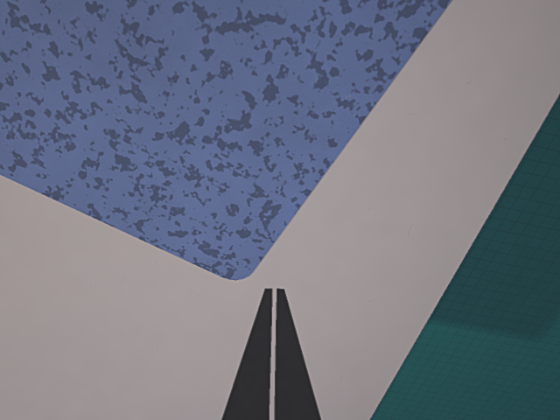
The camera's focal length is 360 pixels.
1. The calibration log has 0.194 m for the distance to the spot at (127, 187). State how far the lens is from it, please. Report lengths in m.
0.194 m.
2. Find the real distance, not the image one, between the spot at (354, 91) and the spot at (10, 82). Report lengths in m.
0.158 m.
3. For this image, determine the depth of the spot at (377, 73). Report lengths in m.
0.161 m.
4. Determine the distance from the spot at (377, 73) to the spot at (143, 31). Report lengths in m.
0.102 m.
